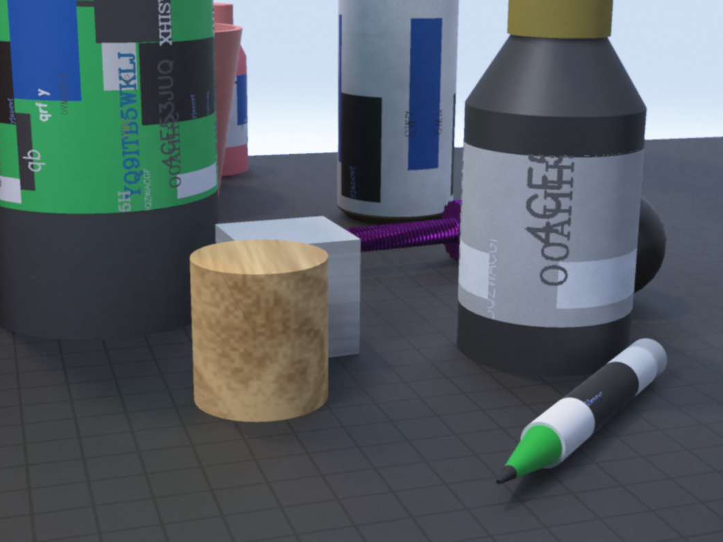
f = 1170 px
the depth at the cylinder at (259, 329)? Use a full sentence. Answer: The depth of the cylinder at (259, 329) is 29.6cm.
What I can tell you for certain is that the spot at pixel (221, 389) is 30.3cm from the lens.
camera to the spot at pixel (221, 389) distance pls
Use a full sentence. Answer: Relative to the camera, the spot at pixel (221, 389) sits at a depth of 30.3cm.
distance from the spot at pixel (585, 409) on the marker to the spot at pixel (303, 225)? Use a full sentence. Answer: The Euclidean distance from the spot at pixel (585, 409) on the marker to the spot at pixel (303, 225) measures 11.6cm.
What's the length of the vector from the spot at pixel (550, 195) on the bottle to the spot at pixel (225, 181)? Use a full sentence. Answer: The spot at pixel (550, 195) on the bottle and the spot at pixel (225, 181) are 31.5cm apart.
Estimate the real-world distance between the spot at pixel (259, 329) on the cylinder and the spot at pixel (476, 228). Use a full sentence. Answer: Taking depth into account, the spot at pixel (259, 329) on the cylinder and the spot at pixel (476, 228) are 7.7cm apart.
